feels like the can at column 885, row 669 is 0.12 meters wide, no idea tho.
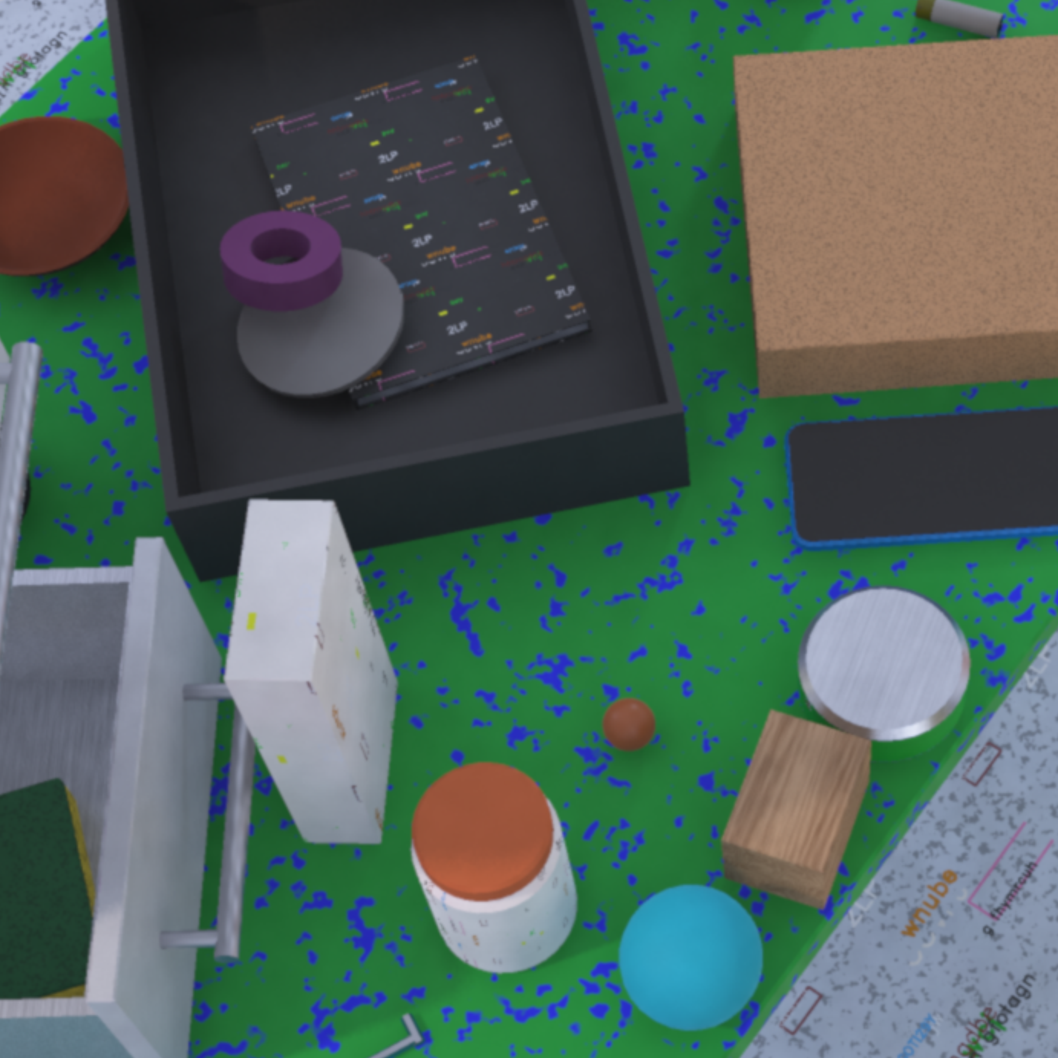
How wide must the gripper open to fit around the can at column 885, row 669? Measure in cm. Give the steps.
Depth ≈ 119.7 cm
Opposite edges: (810, 621), (958, 716)
Apparent size = √((958 - 810)² + (716 - 621)²) = 176 px
Focal length ≈ 2430 px
Real size = depth · apparent size / focal length = 119.7 · 176 / 2430 = 8.7 cm
